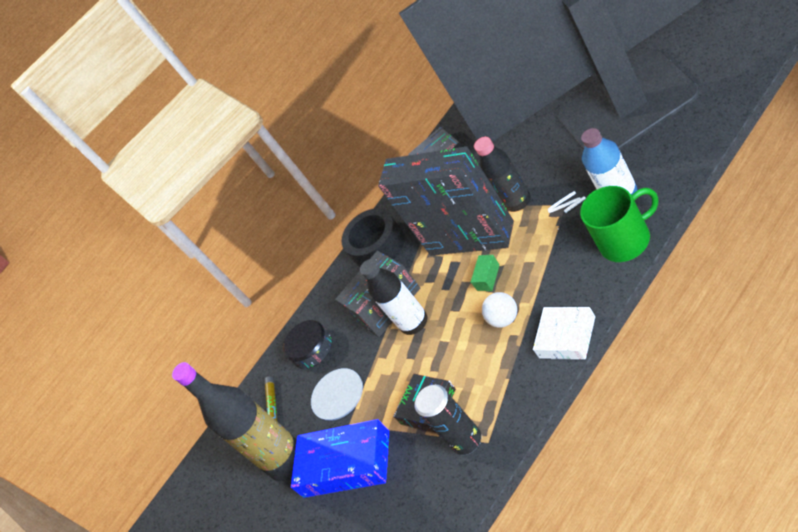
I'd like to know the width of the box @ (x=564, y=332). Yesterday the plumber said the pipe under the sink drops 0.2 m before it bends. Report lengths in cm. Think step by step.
Distance ≈ 169.1 cm
Edges: (537, 331), (590, 333)
Apparent size = √((590 - 537)² + (333 - 331)²) = 53 px
Focal length ≈ 1090 px
True size = distance · apparent size / focal length = 169.1 · 53 / 1090 = 8.2 cm
